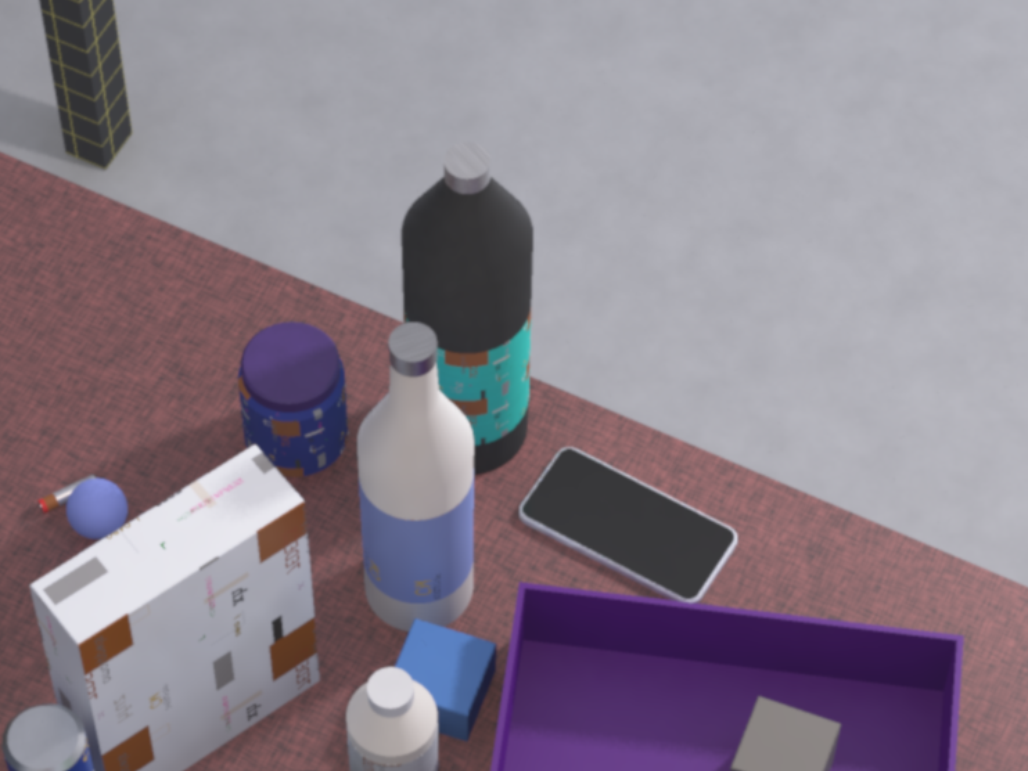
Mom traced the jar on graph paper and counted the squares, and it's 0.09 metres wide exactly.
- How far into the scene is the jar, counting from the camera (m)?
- It's 2.64 metres away.
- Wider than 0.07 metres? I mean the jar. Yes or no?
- yes
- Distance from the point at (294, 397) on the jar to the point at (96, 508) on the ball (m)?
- It comes to 0.19 metres.
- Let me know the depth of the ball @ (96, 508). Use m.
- It's 2.67 metres away.
